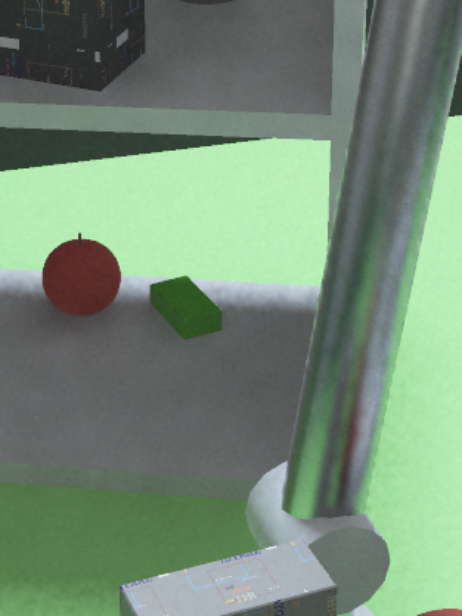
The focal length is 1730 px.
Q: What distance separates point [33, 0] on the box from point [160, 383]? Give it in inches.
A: Approx. 13.2 inches
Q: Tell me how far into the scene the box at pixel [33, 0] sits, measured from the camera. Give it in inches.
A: Approx. 40.7 inches
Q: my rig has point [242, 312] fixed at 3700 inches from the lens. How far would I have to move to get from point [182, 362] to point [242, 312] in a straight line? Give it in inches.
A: Approx. 3.3 inches
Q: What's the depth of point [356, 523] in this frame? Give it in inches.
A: Approx. 37.3 inches
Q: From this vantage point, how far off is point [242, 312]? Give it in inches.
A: That 3700 inches doesn't fit this picture. I'd estimate 52.9 inches.
